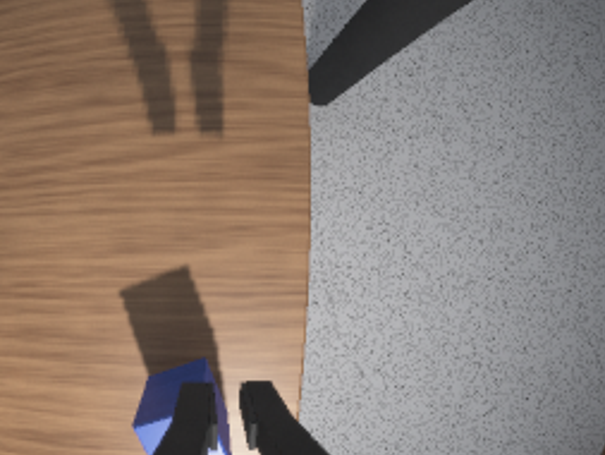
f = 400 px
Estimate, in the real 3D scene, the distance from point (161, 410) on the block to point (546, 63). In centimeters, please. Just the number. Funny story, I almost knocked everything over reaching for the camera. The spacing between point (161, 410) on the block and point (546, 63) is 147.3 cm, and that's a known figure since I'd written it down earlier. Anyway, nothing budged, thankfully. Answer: 147.3
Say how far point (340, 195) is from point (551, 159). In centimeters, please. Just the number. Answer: 75.7
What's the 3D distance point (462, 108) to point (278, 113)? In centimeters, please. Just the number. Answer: 101
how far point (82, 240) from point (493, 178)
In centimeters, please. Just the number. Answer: 113.9
